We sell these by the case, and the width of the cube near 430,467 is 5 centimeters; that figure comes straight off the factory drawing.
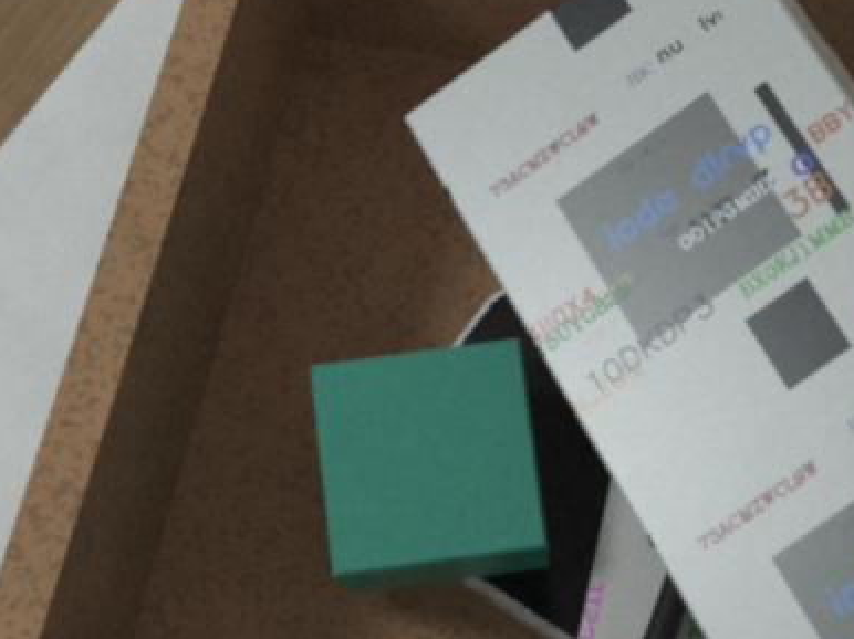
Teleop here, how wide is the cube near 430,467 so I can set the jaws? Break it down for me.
Actual size = 5.0 cm (given)
There's nothing to calculate: the width is 5.0 cm.
